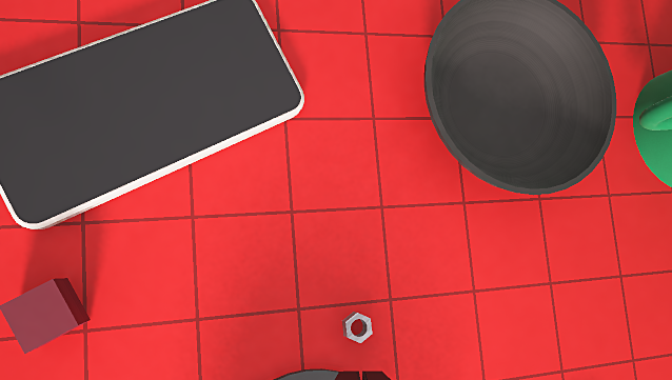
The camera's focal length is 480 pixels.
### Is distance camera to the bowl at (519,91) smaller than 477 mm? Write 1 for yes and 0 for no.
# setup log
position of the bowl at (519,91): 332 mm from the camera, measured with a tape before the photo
1

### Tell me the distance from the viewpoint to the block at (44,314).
219 mm

